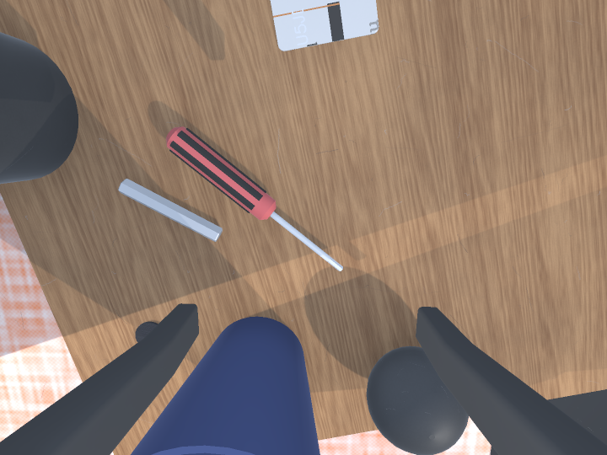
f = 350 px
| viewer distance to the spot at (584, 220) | 21 cm. |
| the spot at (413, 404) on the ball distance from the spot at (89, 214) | 21 cm. |
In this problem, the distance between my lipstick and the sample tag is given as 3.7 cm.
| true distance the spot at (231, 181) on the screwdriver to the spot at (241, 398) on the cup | 11 cm. |
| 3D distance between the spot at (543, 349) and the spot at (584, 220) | 9 cm. |
